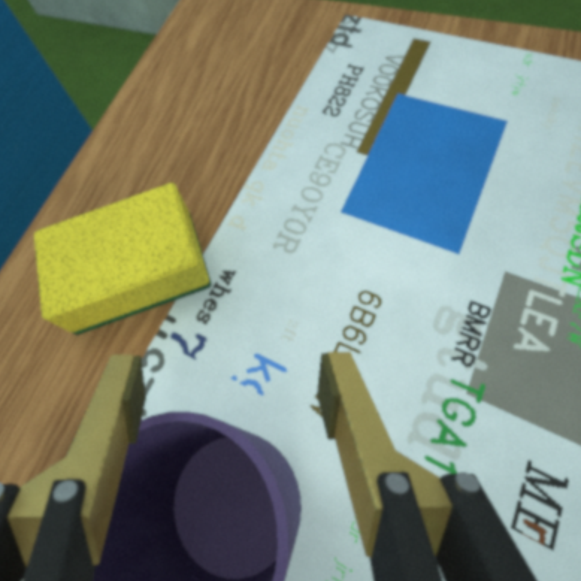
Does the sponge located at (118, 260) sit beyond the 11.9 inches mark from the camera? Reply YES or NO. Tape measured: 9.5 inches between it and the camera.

NO

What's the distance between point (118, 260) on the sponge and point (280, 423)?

Straight-line distance, point (118, 260) on the sponge to point (280, 423): 5 inches.

